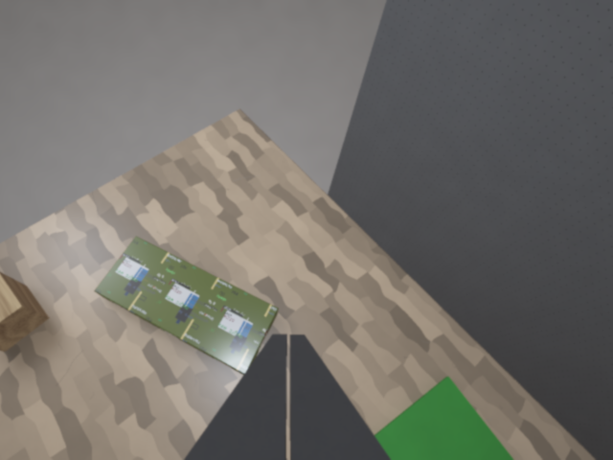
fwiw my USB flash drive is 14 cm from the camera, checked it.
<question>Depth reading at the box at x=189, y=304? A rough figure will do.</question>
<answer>Approximately 35 cm</answer>
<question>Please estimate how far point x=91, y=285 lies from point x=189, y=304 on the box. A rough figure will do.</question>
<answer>Approximately 12 cm</answer>
